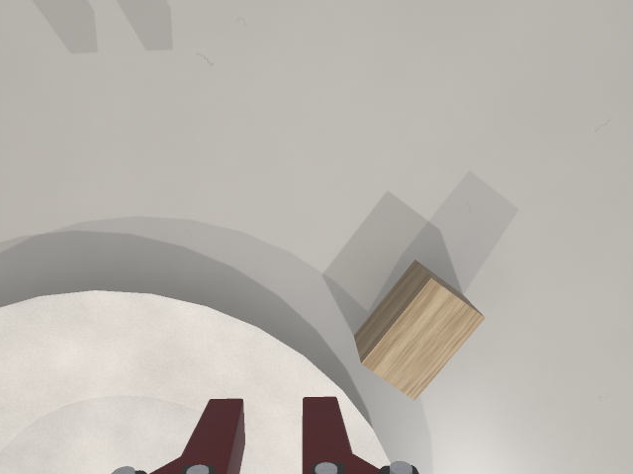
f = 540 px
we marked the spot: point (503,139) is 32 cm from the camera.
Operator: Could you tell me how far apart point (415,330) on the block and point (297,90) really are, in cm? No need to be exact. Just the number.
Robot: 15
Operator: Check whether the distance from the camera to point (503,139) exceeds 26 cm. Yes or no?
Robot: Yes.
